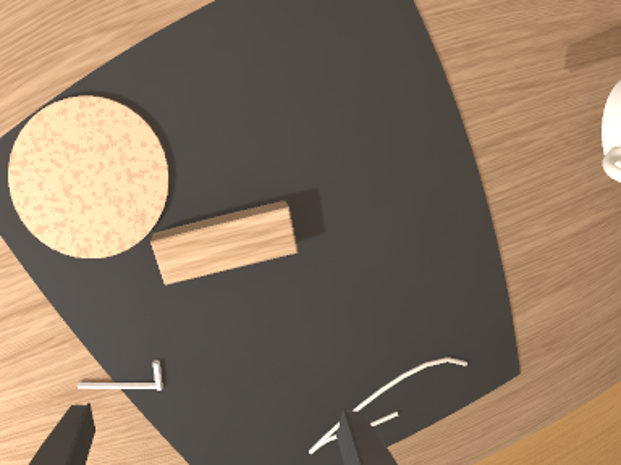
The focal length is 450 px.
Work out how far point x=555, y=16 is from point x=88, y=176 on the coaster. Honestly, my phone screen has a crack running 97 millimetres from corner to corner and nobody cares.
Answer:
342 millimetres
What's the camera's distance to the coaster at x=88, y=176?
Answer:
241 millimetres
